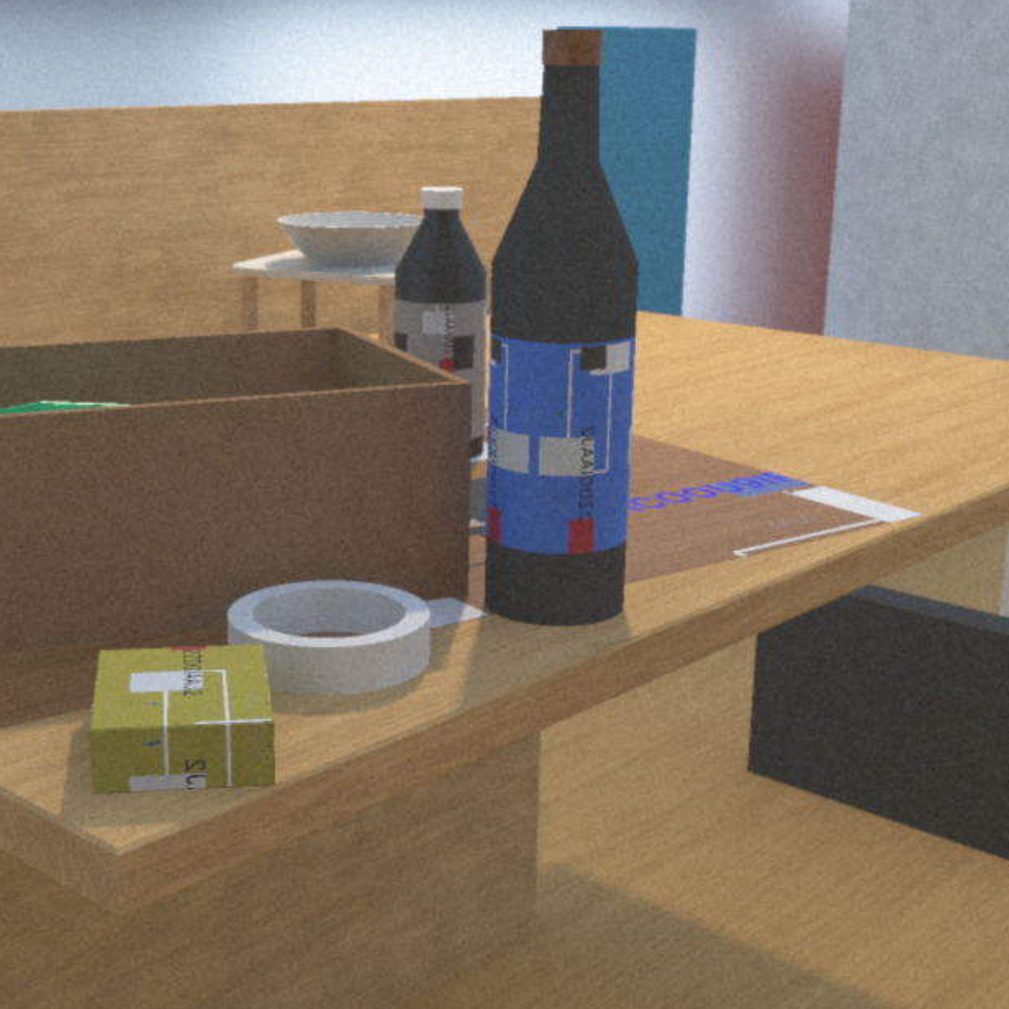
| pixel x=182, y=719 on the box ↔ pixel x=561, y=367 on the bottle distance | 0.281 meters |
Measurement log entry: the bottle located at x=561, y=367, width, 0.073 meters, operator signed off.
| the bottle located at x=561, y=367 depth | 0.832 meters |
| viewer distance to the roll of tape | 0.858 meters |
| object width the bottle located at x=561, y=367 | 0.073 meters |
